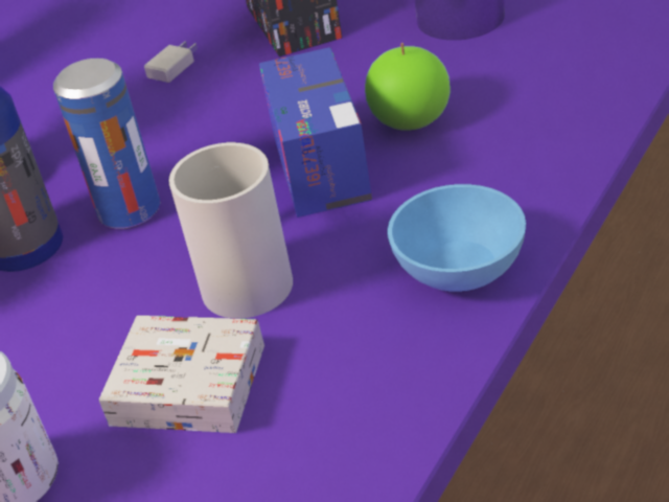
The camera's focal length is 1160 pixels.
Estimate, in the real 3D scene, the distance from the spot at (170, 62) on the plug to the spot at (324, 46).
0.149 meters
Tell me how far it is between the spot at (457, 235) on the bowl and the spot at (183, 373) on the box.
Straight line: 0.236 meters.
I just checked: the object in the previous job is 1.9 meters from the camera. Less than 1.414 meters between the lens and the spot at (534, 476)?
no
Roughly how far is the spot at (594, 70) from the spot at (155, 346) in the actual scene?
I get 0.481 meters.
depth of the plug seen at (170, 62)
Estimated at 1.115 meters.
